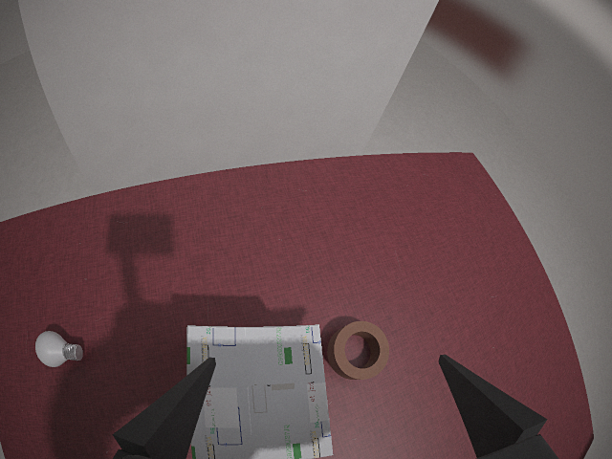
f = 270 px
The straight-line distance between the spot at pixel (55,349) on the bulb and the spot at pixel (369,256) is 30.7 cm.
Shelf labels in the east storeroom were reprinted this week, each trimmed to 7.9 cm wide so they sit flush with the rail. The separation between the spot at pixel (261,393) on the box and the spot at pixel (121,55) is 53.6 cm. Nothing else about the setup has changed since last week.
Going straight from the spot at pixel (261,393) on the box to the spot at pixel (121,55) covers 53.6 cm.
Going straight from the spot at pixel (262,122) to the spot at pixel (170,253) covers 46.7 cm.
